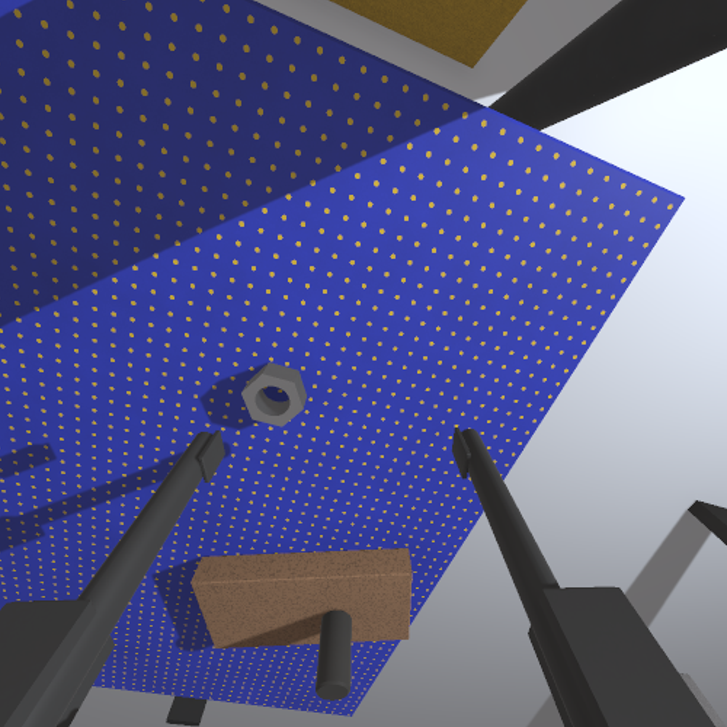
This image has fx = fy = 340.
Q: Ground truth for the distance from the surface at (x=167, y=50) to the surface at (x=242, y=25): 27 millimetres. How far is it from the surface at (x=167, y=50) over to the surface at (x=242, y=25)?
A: 27 millimetres
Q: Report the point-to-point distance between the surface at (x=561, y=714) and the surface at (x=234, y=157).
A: 181 millimetres
